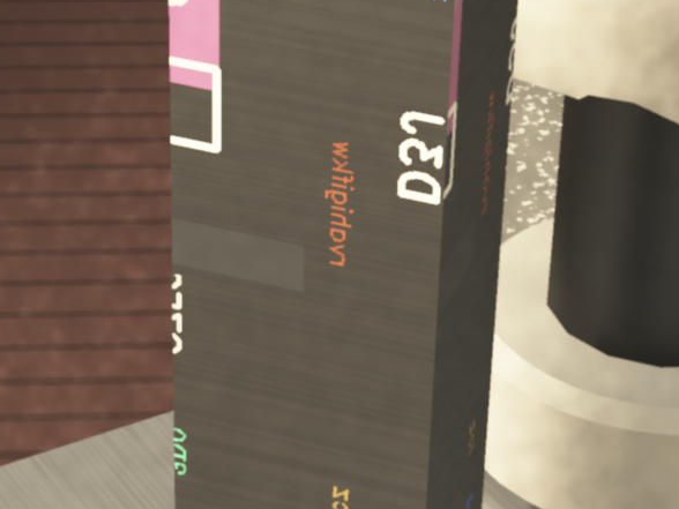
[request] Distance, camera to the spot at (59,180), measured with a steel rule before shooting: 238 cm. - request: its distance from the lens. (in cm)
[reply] 238 cm
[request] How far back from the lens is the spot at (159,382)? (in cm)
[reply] 210.8 cm
